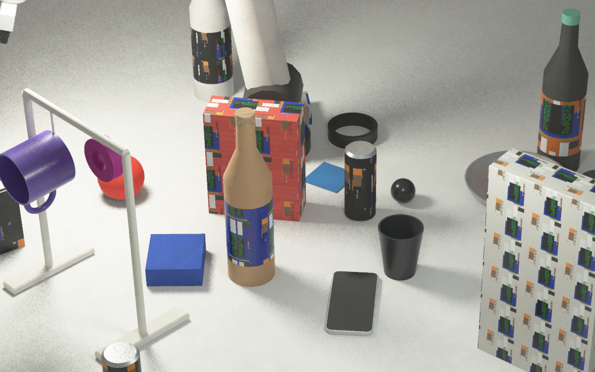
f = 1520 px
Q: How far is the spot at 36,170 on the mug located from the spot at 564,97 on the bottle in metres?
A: about 0.92 metres
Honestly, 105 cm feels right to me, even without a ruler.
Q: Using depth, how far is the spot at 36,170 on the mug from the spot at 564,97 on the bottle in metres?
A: about 0.92 metres
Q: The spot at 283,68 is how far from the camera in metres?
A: about 2.65 metres
